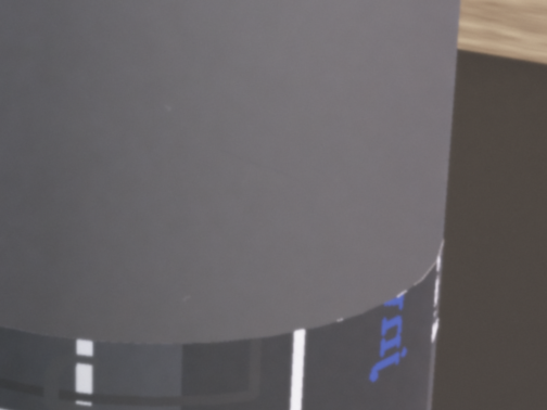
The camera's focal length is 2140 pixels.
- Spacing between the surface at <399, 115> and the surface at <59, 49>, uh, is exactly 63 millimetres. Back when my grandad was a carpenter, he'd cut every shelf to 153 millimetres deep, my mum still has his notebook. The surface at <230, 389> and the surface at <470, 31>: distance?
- 3796 millimetres
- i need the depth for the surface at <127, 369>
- 365 millimetres
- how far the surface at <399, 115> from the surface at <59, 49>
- 63 millimetres
